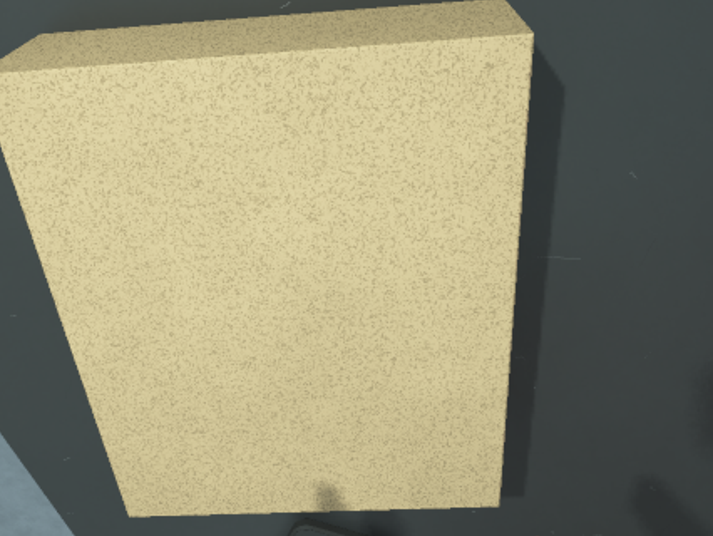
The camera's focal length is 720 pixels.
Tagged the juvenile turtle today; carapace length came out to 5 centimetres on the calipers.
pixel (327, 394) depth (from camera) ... 31 centimetres
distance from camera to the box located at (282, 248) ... 27.5 centimetres
